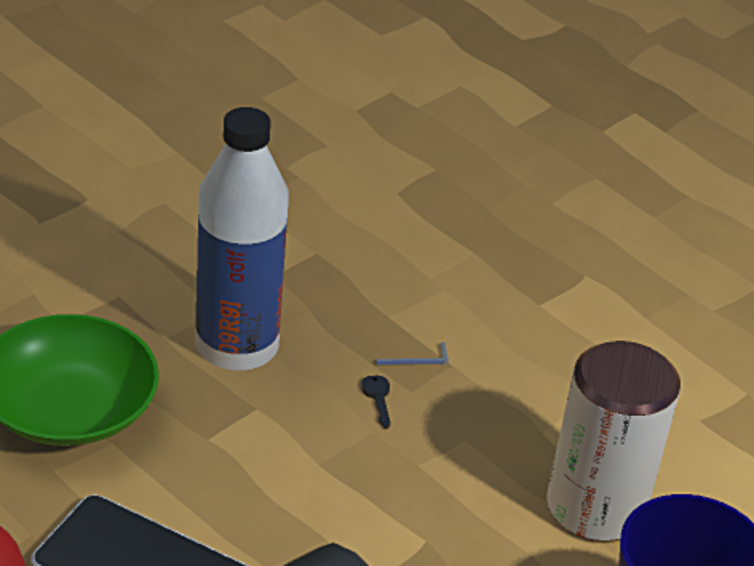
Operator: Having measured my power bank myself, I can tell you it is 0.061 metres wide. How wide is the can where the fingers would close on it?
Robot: Roughly 0.06 metres.
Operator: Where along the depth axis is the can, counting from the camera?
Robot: It's roughly 1.21 metres from the lens.
